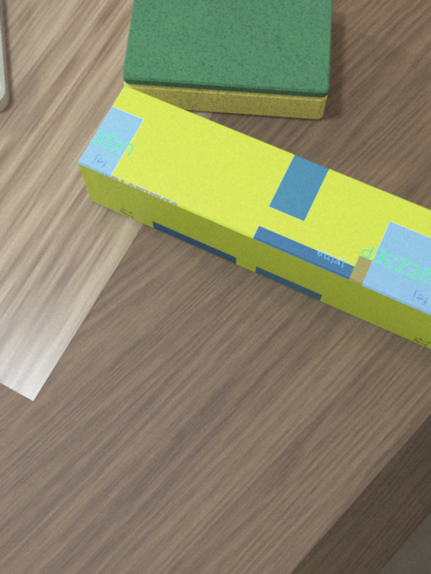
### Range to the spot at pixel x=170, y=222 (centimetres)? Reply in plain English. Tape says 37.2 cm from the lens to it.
The depth of the spot at pixel x=170, y=222 is 37.2 cm.

